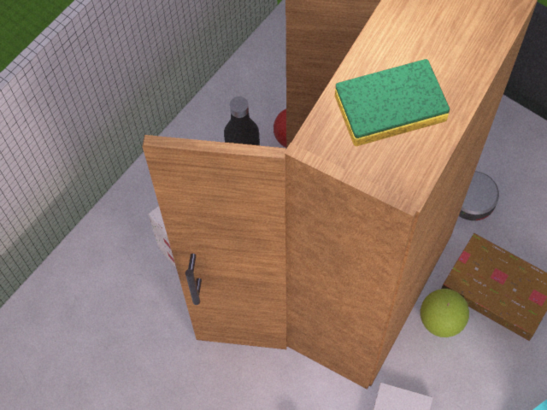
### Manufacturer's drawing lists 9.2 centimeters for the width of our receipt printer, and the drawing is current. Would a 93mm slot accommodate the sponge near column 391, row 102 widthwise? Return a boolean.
true

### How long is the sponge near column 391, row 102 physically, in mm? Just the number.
108

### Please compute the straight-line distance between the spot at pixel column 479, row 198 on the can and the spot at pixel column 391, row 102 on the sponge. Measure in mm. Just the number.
740

